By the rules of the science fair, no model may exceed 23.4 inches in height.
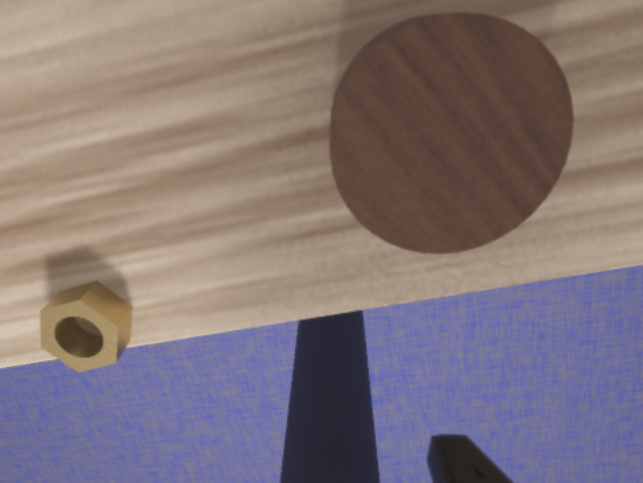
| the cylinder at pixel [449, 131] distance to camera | 4.7 inches. |
